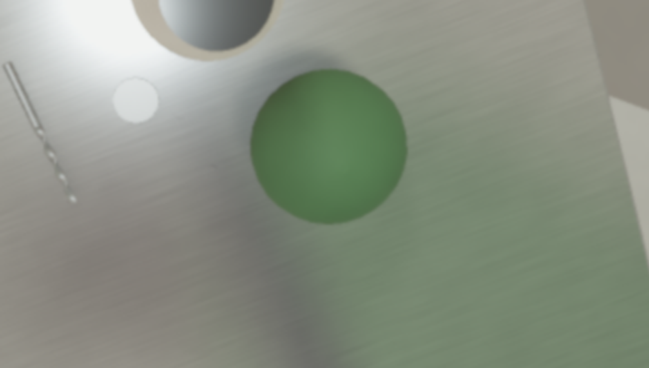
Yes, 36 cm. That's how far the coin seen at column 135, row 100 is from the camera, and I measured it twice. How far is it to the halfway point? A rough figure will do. That would be 18 cm.
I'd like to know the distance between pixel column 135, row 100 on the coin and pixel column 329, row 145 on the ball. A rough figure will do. I get 10 cm.
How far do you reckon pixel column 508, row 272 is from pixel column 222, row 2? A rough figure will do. 27 cm
